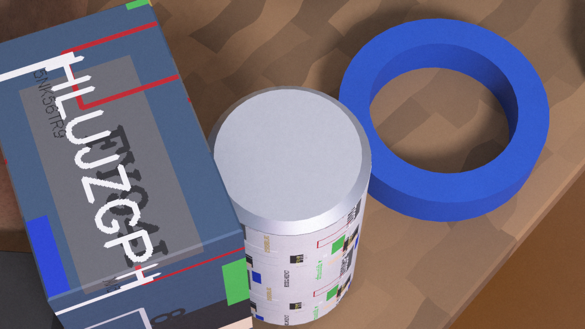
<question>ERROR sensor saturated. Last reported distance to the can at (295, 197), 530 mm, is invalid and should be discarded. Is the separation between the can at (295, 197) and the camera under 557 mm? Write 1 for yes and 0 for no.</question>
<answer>1</answer>
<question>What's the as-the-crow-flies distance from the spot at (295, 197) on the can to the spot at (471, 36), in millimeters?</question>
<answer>about 194 mm</answer>
